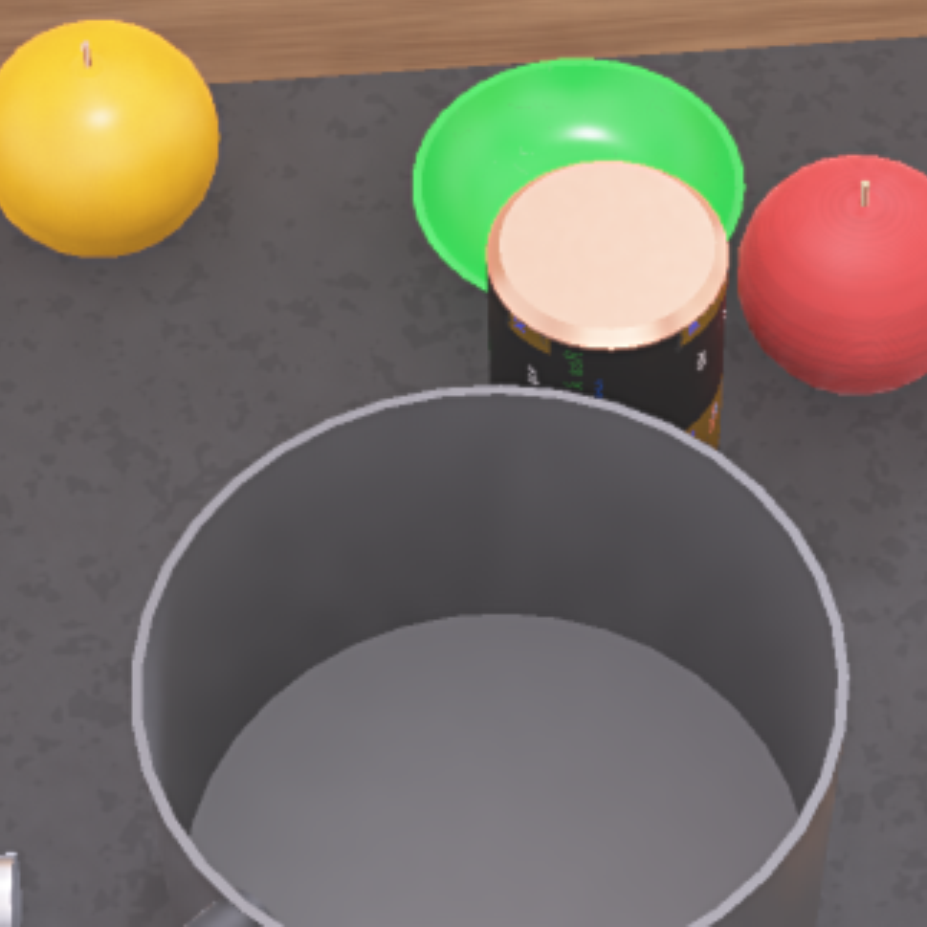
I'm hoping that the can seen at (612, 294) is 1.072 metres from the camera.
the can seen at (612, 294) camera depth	1.192 metres.
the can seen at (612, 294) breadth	0.071 metres.
